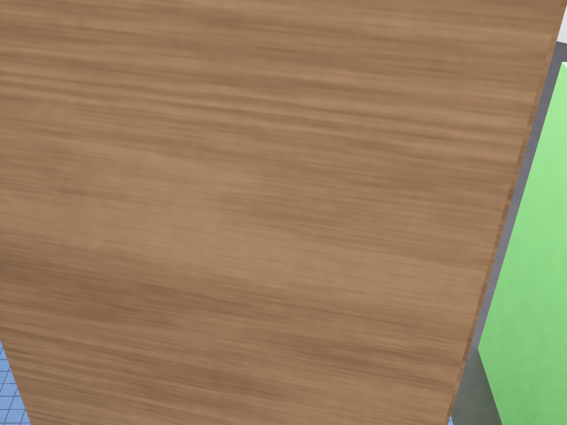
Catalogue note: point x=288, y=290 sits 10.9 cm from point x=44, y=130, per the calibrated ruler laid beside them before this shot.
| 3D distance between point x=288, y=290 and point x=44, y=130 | 10.9 cm. |
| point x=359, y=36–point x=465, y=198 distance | 6.5 cm. |
